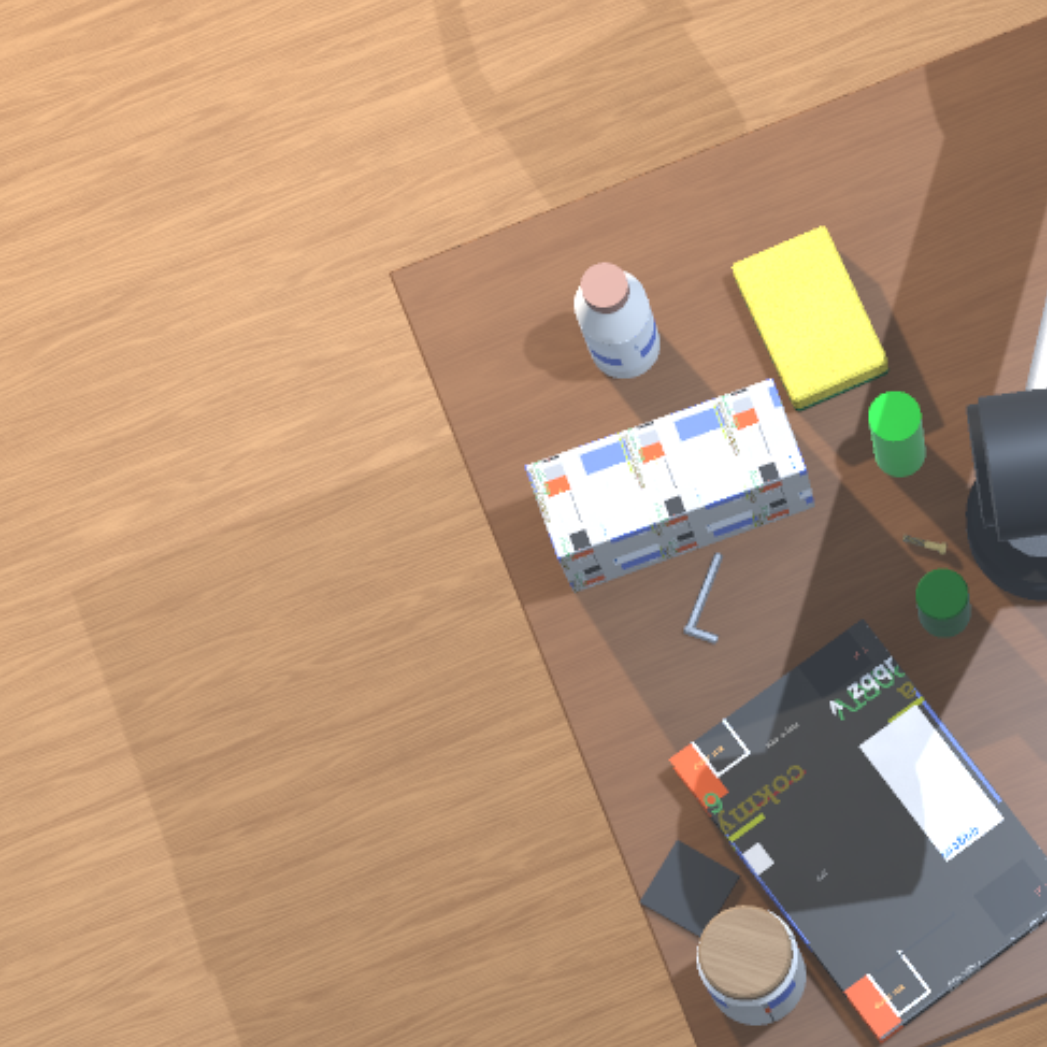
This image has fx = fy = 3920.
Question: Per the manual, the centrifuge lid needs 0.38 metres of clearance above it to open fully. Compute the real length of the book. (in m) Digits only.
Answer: 0.23

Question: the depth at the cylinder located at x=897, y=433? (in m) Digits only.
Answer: 2.52

